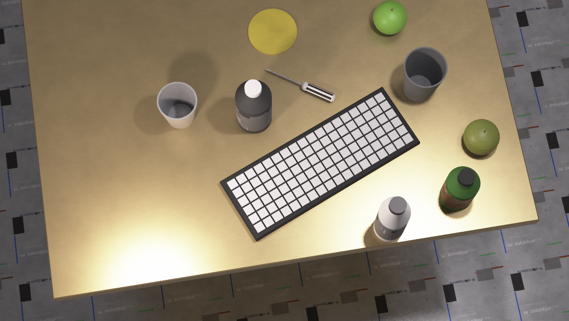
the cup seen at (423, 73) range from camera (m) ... 2.15
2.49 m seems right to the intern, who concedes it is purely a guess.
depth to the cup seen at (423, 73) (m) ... 2.15
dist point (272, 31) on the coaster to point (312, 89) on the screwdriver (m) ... 0.15
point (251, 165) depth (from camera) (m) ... 2.09
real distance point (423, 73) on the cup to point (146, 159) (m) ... 0.55
